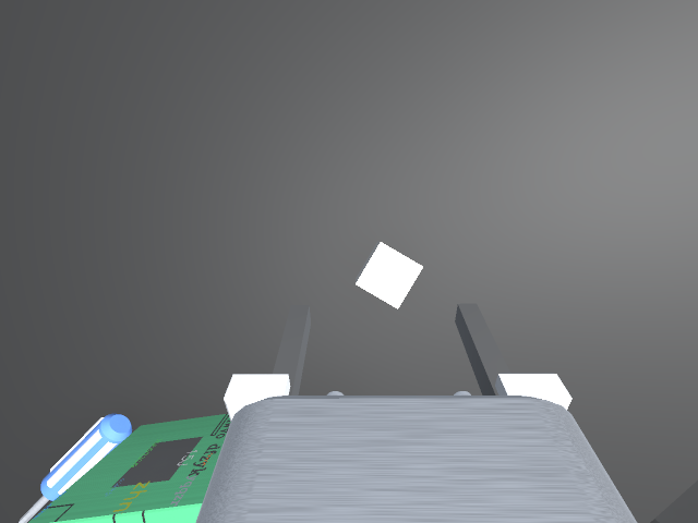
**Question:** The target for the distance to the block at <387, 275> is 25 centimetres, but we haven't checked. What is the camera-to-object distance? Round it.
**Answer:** 18 centimetres

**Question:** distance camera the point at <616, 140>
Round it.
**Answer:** 20 centimetres

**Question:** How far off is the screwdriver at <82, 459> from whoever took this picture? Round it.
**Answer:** 20 centimetres

